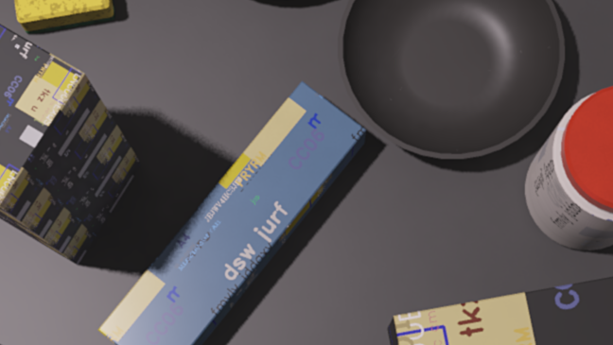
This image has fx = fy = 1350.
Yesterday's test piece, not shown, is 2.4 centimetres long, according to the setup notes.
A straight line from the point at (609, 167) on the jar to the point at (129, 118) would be 30.1 centimetres long.
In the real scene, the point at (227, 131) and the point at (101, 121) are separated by 14.4 centimetres, point to point.
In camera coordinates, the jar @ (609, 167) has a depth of 69.5 centimetres.
